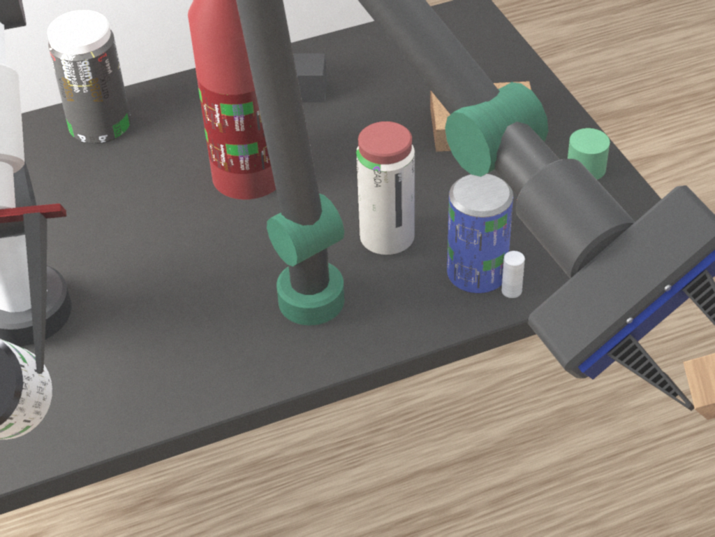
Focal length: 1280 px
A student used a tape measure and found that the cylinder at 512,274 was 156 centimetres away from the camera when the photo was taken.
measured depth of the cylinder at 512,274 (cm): 156
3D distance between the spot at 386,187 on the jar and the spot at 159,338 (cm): 33.3
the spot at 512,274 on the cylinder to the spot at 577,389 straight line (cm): 102.4
